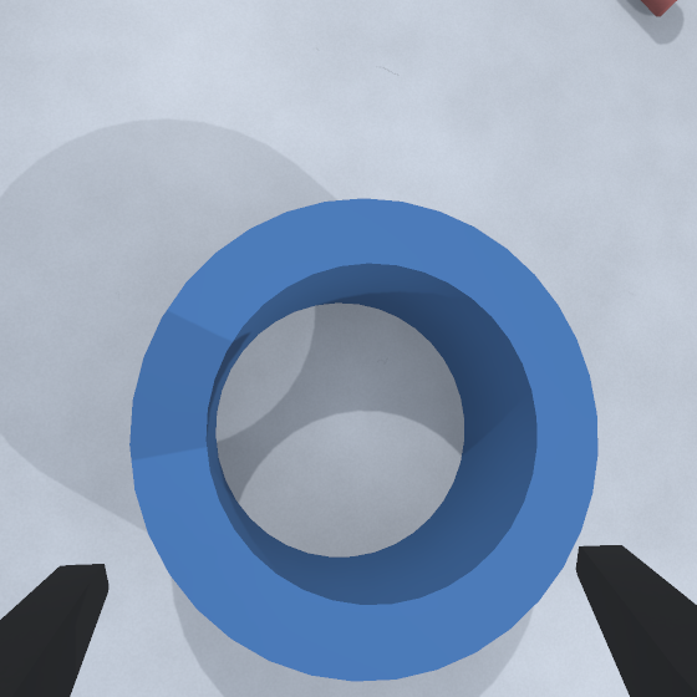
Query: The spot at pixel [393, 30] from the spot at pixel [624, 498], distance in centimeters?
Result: 17.1 cm
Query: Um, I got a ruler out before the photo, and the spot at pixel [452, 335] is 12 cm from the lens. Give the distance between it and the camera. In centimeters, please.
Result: 12 cm
